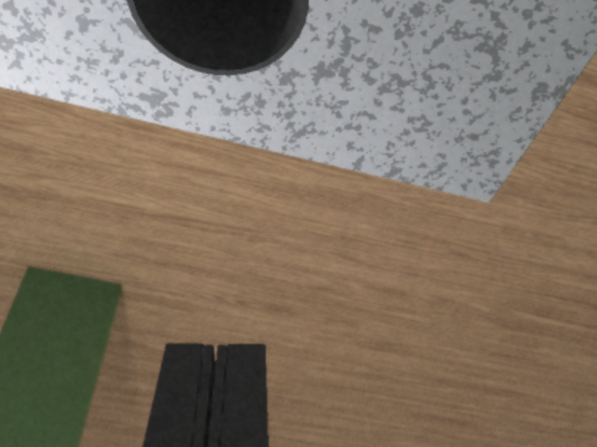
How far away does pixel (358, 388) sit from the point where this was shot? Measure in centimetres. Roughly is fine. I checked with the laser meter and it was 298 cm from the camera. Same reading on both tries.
The depth is 298 cm.

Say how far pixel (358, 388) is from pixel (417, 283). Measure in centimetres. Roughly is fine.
Straight line: 79 cm.

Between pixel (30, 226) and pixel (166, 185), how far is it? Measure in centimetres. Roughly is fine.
It comes to 54 cm.

